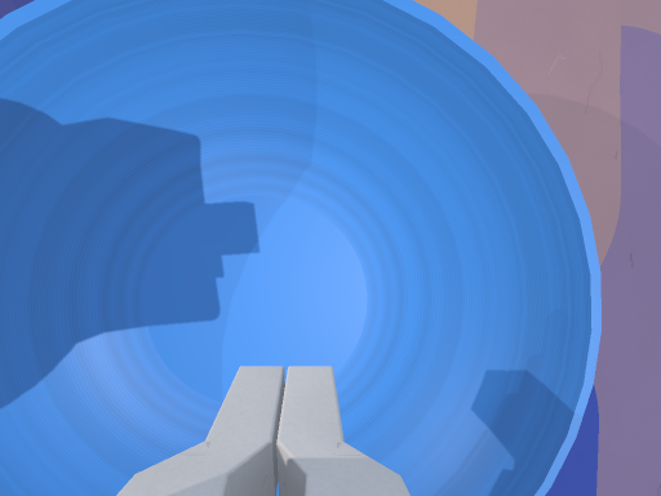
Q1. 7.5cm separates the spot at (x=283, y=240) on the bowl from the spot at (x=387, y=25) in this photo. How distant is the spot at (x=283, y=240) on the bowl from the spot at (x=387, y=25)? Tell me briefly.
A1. According to the information above, 7.5cm.

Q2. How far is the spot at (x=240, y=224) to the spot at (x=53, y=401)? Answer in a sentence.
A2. It comes to 7.9cm.

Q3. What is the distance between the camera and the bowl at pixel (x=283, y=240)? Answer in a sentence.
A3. The camera is 16.4cm from the bowl at pixel (x=283, y=240).

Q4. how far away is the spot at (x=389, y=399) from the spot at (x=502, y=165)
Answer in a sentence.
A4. It comes to 9cm.

